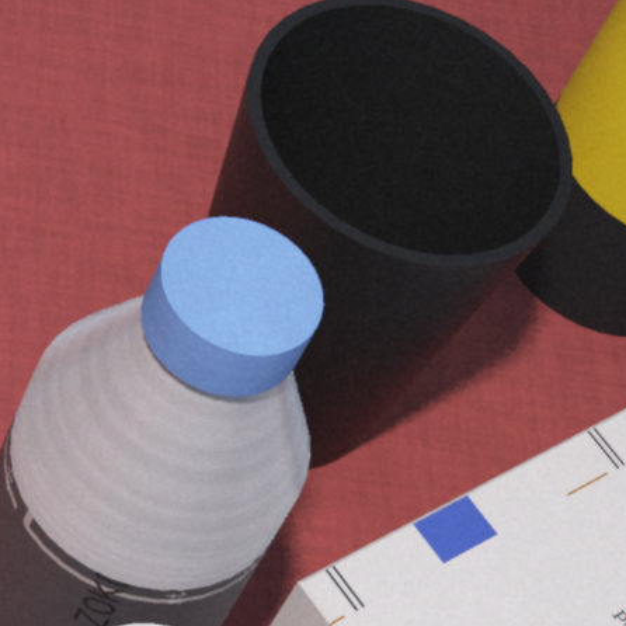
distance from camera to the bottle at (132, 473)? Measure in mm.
roughly 490 mm

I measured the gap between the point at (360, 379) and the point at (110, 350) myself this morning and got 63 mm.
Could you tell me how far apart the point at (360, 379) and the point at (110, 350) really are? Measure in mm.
63 mm

